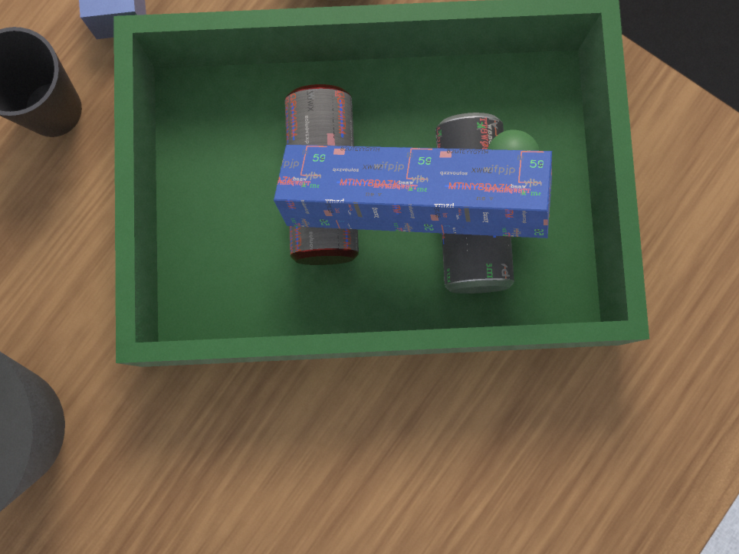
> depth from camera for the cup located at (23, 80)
around 71 centimetres
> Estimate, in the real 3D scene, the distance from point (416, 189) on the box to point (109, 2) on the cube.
around 30 centimetres
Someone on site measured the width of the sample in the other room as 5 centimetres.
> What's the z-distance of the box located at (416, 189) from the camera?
around 60 centimetres
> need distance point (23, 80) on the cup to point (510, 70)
around 40 centimetres
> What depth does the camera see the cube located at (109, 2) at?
around 70 centimetres
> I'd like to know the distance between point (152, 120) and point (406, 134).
around 21 centimetres
